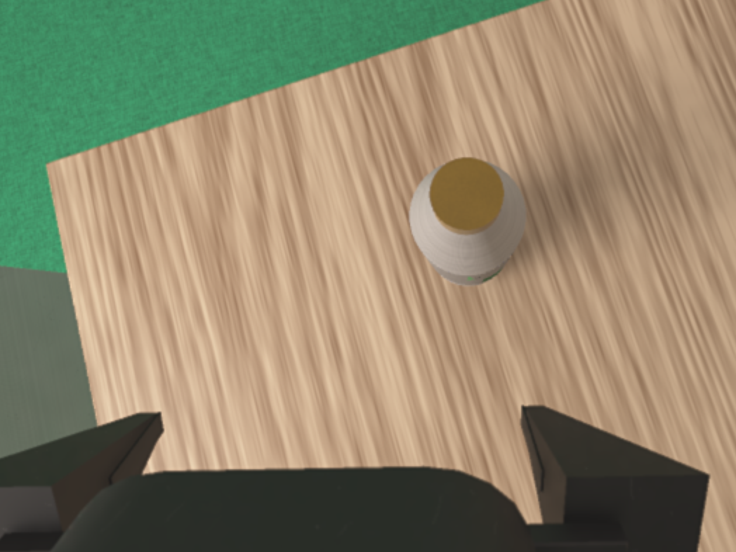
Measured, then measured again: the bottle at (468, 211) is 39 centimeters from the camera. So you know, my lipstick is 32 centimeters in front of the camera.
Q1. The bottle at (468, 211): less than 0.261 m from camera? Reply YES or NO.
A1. NO

